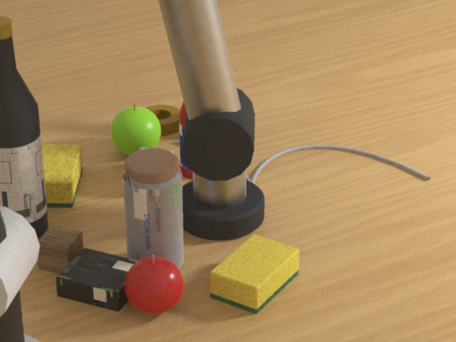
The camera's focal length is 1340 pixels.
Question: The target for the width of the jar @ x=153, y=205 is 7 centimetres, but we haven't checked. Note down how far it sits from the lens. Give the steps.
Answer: Actual size ≈ 6.9 cm
Endpoints: (124, 209), (181, 208)
Apparent size = √((181 - 124)² + (209 - 208)²) = 57 px
Depth = focal length · actual size / apparent size = 1340 · 6.9 / 57 = 162.2 cm
